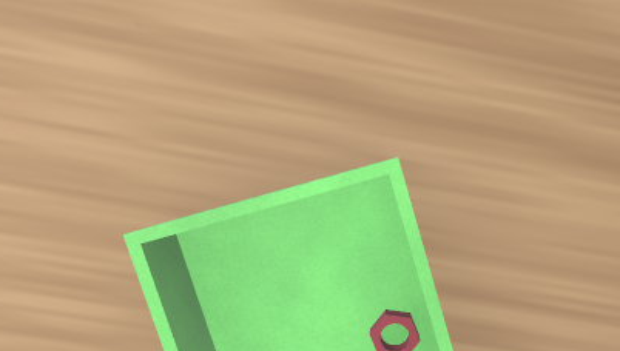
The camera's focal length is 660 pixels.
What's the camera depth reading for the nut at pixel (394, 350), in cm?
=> about 18.8 cm
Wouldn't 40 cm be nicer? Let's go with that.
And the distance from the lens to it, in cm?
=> about 18.8 cm
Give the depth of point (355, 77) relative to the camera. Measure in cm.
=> about 19.5 cm
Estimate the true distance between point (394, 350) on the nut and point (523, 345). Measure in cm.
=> about 4.1 cm
